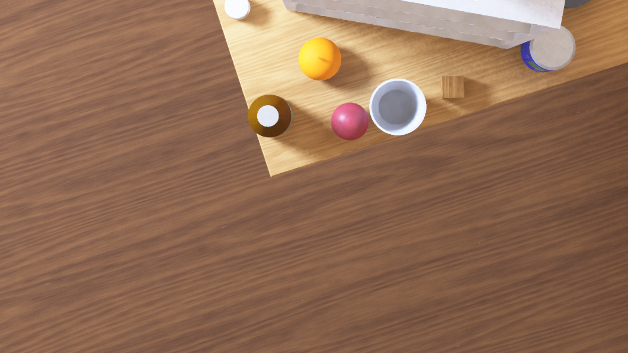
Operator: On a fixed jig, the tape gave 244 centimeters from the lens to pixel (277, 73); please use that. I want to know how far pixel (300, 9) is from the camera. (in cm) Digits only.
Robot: 242
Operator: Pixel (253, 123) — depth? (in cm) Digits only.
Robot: 232
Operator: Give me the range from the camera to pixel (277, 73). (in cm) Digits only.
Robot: 244
